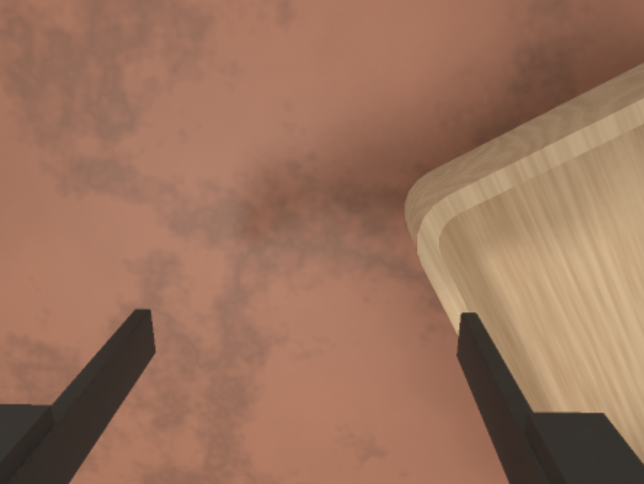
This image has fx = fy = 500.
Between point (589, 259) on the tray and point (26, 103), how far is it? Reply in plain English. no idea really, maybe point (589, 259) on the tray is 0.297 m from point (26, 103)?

Point (589, 259) on the tray and point (26, 103) are 0.242 m apart.

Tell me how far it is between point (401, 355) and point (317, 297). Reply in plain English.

As the crow flies, point (401, 355) to point (317, 297) is 0.048 m.

